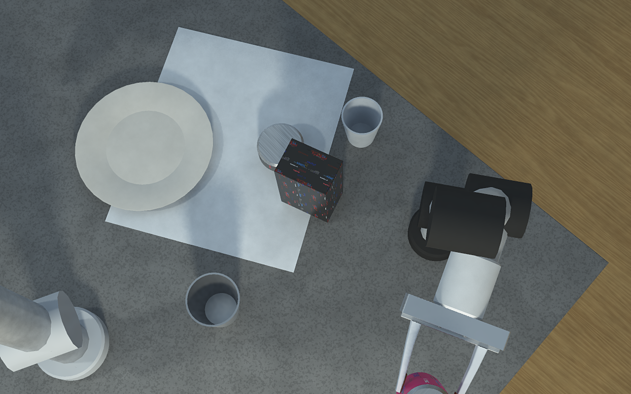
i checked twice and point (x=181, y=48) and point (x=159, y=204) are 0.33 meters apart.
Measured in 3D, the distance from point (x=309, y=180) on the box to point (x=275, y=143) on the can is 0.19 meters.
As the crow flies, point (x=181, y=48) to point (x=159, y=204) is 0.33 meters.
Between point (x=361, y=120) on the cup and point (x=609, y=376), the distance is 1.28 meters.
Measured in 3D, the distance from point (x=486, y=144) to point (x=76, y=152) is 1.44 meters.
